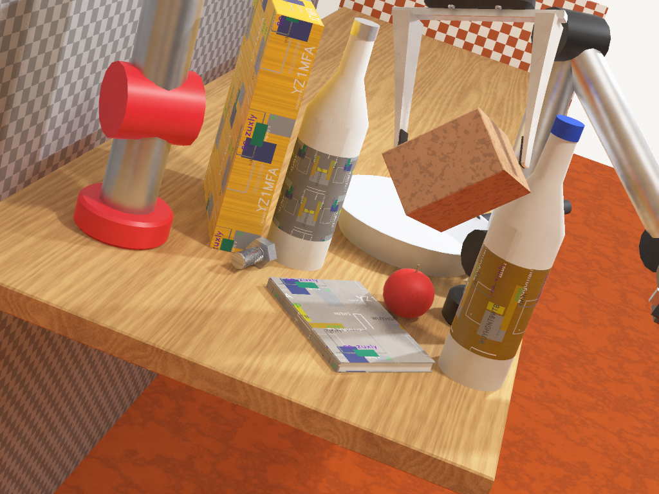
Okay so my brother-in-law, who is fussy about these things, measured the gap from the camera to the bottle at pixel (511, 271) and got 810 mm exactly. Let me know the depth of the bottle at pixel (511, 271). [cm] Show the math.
Distance from the camera = 81.0 cm (your figure)
So the depth is 81.0 cm.
